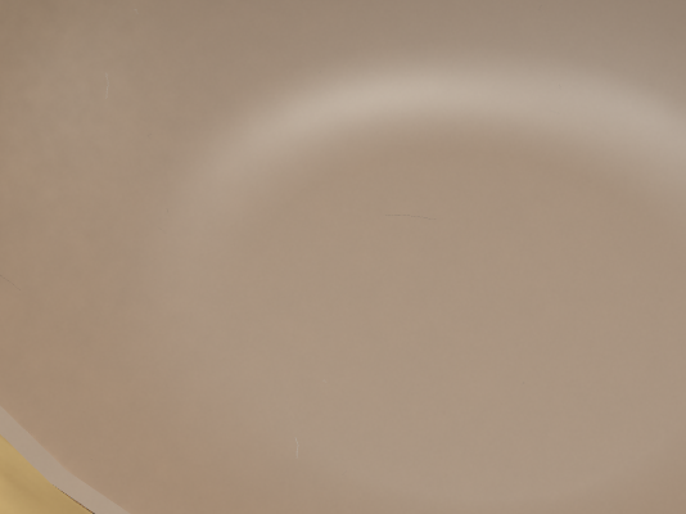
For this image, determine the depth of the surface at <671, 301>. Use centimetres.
48 cm
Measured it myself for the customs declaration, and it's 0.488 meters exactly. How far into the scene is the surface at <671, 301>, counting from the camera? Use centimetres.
48.8 cm
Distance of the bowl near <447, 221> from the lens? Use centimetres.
49.8 cm
